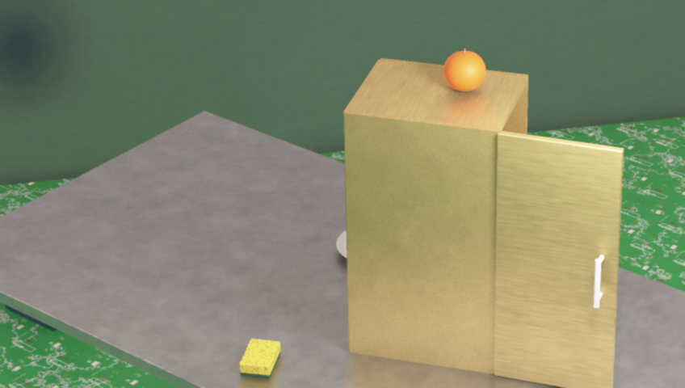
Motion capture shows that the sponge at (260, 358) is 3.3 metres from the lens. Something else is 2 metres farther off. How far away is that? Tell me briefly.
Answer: It works out to 5.3 metres.
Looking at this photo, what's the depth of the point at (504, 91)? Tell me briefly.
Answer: It's 3.2 metres away.
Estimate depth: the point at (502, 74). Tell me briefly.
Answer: The camera is 3.3 metres from the point at (502, 74).
